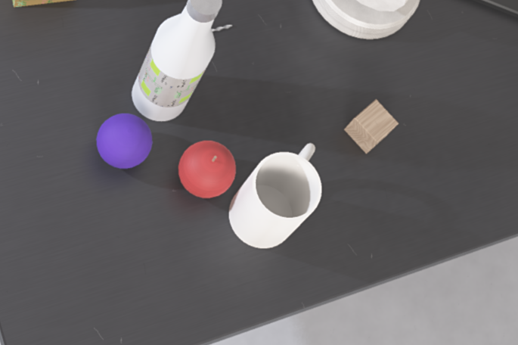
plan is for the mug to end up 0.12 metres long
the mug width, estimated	0.07 metres.
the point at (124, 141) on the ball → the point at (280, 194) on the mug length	0.19 metres.
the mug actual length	0.11 metres.
